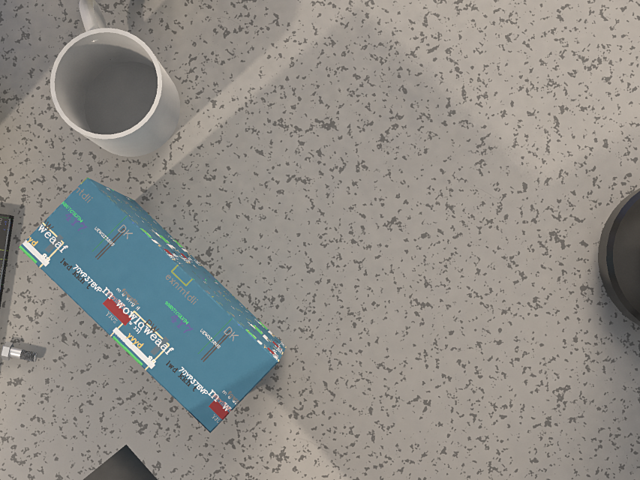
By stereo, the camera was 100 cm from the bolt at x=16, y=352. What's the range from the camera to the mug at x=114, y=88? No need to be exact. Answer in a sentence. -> The distance between the lens and the mug at x=114, y=88 is 102 cm.
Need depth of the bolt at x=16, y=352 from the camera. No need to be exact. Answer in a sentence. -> The camera depth at the bolt at x=16, y=352 is 100 cm.
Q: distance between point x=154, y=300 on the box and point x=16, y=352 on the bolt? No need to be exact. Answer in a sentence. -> The 3D distance between point x=154, y=300 on the box and point x=16, y=352 on the bolt comes to 25 cm.
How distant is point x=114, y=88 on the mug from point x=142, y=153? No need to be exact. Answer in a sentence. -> The direct distance between point x=114, y=88 on the mug and point x=142, y=153 works out to 6 cm.
